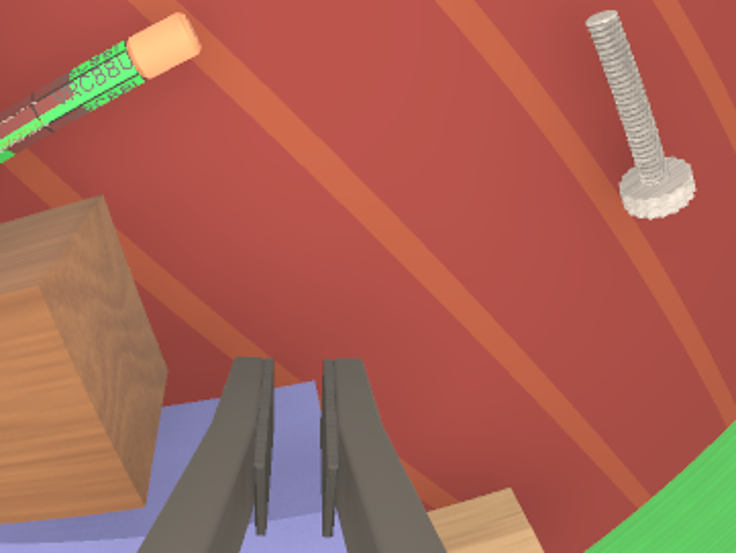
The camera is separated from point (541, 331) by 158 millimetres.
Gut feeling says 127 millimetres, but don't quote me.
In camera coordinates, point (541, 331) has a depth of 158 millimetres.
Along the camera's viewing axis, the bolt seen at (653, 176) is 131 millimetres out.
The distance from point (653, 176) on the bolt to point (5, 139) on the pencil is 143 millimetres.
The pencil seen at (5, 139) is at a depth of 102 millimetres.
